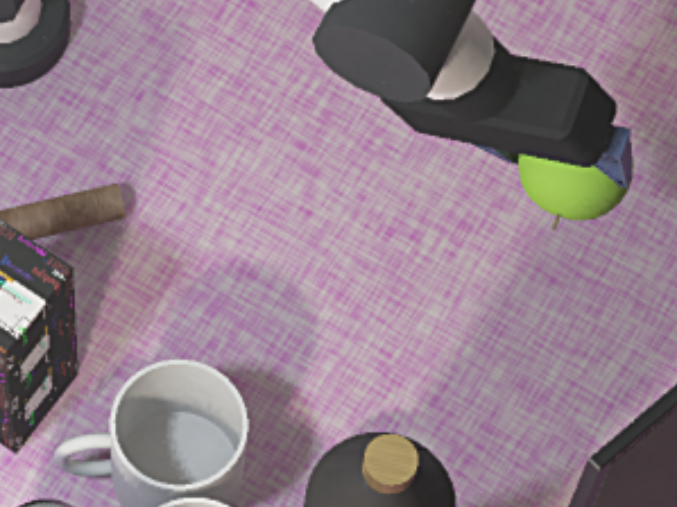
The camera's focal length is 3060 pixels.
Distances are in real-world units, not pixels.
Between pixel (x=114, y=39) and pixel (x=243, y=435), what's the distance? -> 1.2 ft
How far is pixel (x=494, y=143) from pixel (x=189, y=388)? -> 0.9 ft
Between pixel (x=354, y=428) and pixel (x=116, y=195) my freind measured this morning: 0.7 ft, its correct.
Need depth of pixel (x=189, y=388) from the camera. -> 6.2 ft
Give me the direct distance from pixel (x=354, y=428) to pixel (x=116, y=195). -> 0.7 ft
